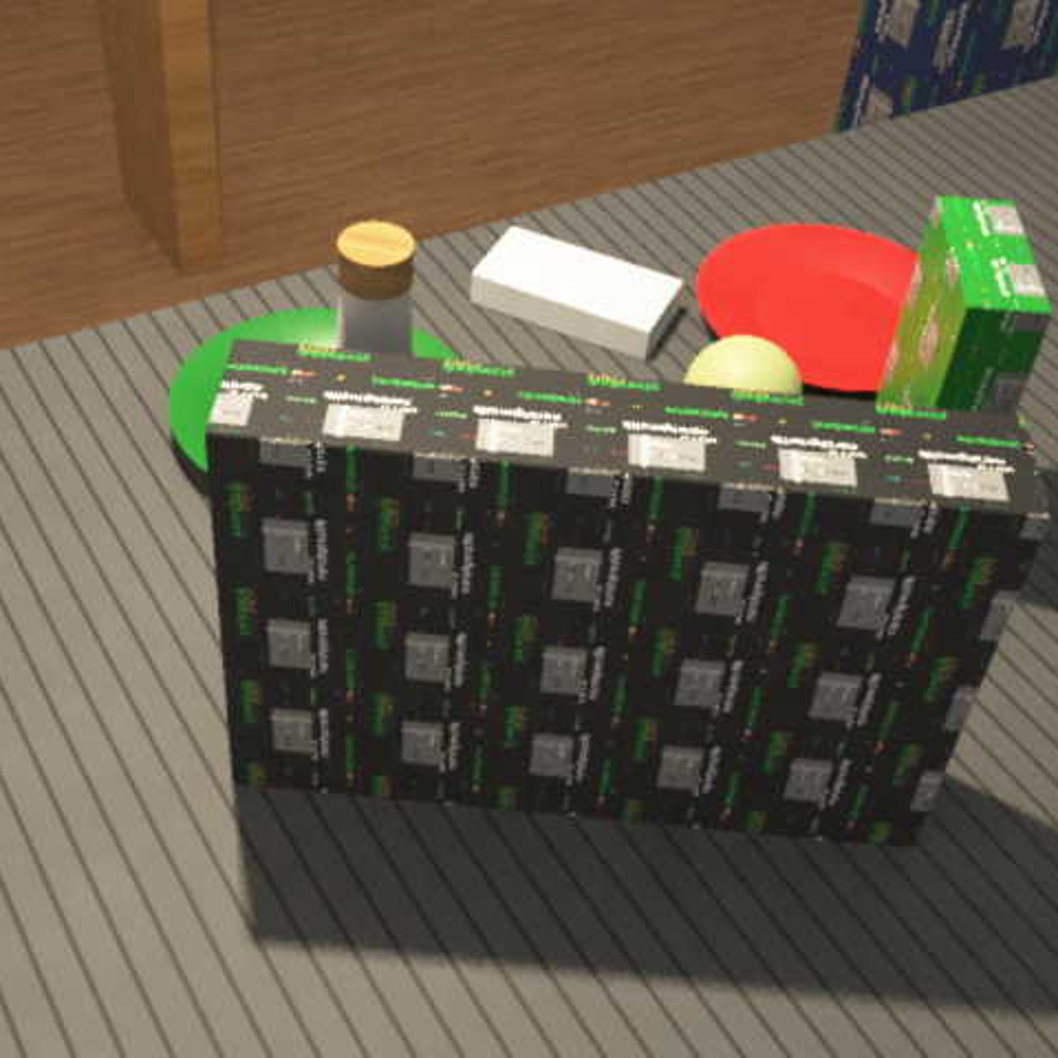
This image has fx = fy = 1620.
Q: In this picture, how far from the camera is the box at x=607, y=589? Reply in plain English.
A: About 62.7 cm.
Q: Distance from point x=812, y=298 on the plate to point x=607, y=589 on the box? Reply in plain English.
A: It's about 46.1 cm.
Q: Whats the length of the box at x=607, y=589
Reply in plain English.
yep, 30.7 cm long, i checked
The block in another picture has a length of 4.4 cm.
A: The stated value is 30.7 cm.
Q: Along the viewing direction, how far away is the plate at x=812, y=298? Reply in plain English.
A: 102.7 cm.
